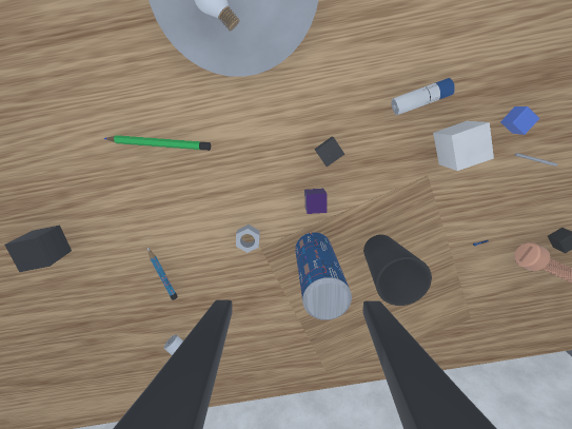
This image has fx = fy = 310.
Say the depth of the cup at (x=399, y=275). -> approx. 42.5 cm
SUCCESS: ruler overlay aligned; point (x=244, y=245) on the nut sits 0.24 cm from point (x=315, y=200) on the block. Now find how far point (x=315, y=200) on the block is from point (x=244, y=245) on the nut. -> It looks closer to 12 cm, so I'd double-check that 0.24 cm.
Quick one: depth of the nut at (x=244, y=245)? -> approx. 43.9 cm
